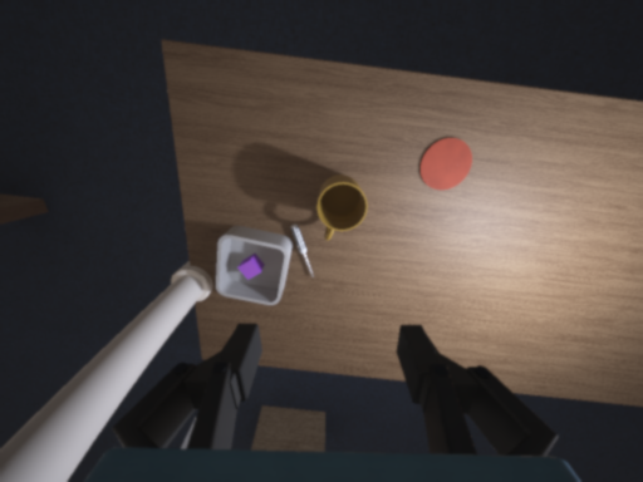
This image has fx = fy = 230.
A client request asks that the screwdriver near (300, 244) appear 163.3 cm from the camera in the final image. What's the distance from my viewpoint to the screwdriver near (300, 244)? Roughly 50.2 cm.
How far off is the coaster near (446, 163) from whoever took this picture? Approximately 44 cm.
